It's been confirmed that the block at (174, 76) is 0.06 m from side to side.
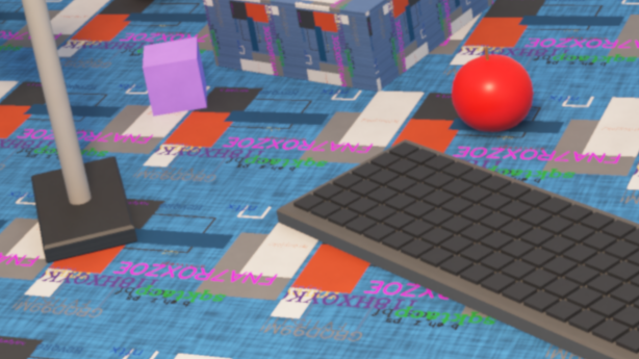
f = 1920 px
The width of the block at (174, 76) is 0.06 m.
